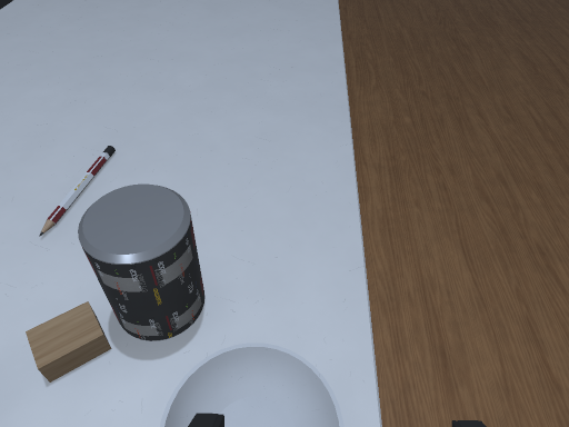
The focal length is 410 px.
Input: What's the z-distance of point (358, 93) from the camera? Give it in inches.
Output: 92.6 inches.
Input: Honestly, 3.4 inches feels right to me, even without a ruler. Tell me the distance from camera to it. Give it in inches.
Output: 92.6 inches.
